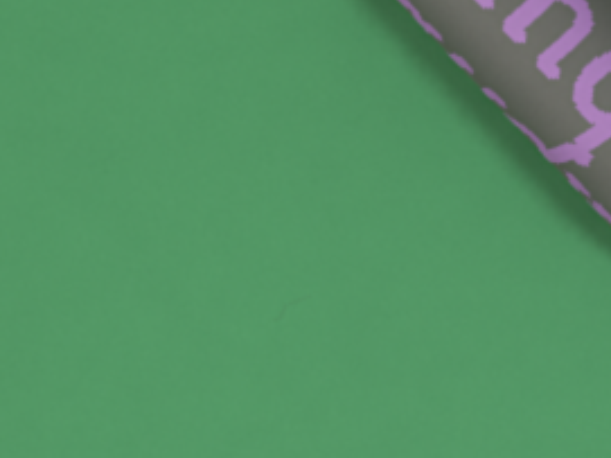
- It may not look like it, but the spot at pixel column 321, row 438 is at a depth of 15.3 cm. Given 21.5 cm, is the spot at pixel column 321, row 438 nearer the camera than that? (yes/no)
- yes
